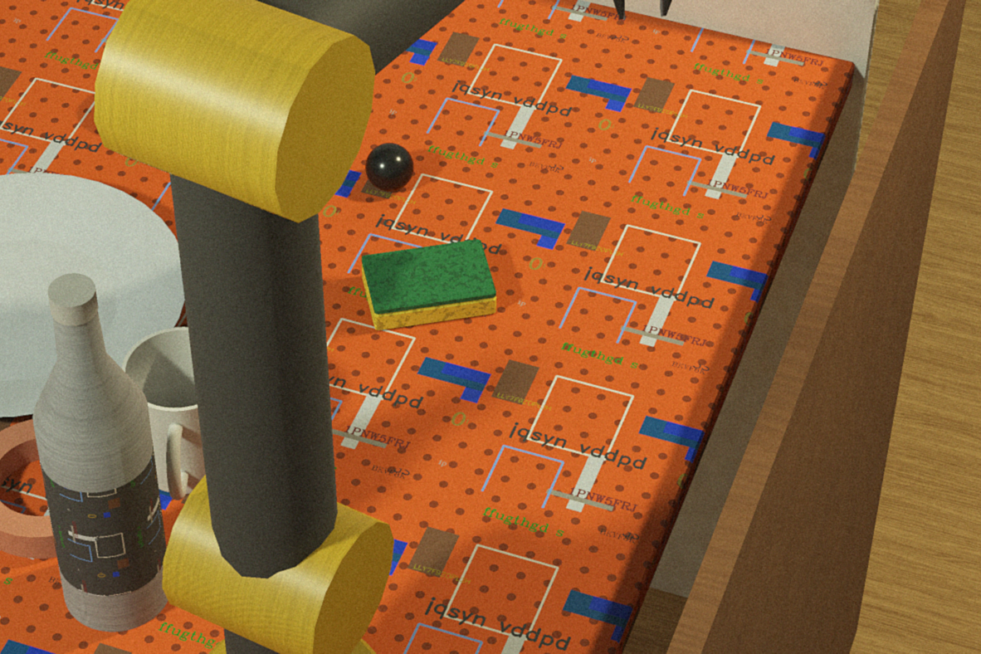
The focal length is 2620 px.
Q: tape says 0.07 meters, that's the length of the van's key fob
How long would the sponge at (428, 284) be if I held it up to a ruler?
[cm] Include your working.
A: Depth ≈ 203.9 cm
Edges: (366, 293), (491, 275)
Size in pixels = √((491 - 366)² + (293 - 275)²) = 126 px
Physical size = depth × size in pixels / focal length = 203.9 × 126 / 2620 = 9.8 cm
